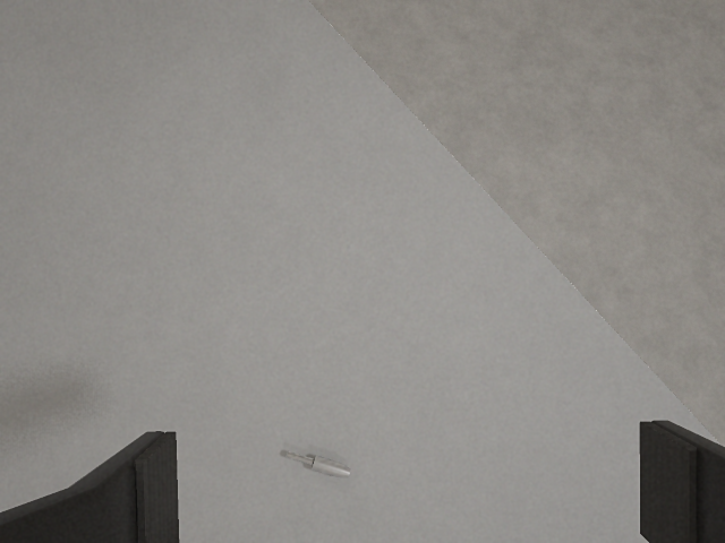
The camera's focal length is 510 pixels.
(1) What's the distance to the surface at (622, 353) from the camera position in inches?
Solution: 15.2 inches
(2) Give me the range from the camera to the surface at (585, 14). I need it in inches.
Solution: 57.5 inches
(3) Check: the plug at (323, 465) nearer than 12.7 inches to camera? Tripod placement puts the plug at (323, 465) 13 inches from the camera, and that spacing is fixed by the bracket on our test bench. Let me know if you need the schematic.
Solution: No
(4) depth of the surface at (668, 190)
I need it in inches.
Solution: 52 inches
